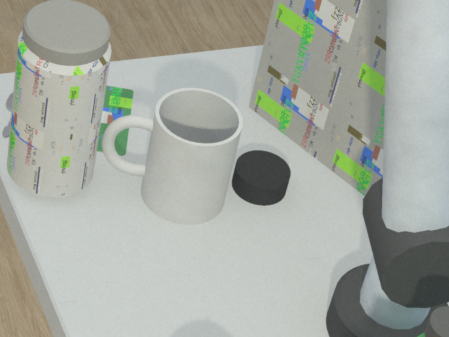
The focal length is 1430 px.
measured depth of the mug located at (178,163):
109.4 cm.
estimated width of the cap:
4.5 cm.
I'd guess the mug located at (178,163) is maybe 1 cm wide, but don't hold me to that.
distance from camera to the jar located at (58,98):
105.1 cm.
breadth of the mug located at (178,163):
10.3 cm.
